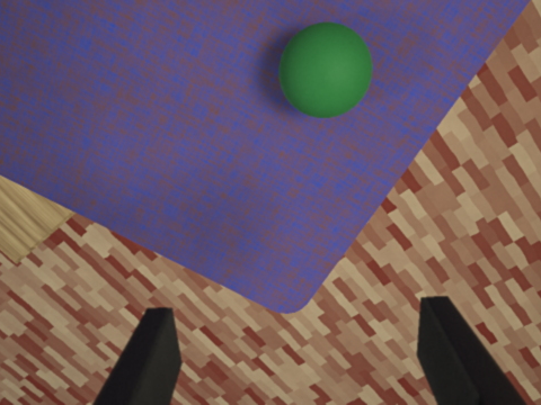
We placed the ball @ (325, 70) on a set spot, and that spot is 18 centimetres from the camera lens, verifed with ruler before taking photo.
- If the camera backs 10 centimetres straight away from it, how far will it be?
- 28 centimetres
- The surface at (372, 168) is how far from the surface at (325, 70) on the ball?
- 7.7 centimetres
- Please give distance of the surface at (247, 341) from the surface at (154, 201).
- 87.9 centimetres
